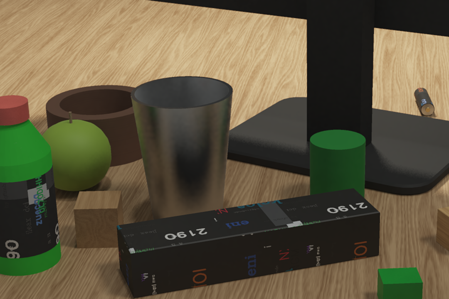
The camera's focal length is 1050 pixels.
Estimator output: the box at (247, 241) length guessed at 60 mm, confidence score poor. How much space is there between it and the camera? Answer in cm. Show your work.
True size: about 19.6 cm
Opposite edges: (119, 262), (379, 221)
Apparent size = sqrt((379 - 119)^2 + (262 - 221)^2) = 263 px
Distance from the camera = focal length * true size / apparent size = 1050 * 19.6 / 263 = 78.3 cm
